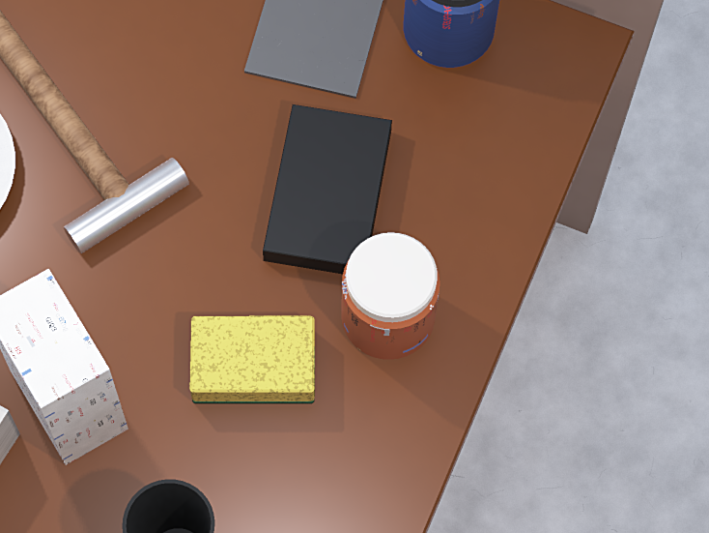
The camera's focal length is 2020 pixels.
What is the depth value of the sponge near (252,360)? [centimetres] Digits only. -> 164
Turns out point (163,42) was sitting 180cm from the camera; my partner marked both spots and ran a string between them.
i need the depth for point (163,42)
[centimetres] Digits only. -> 180
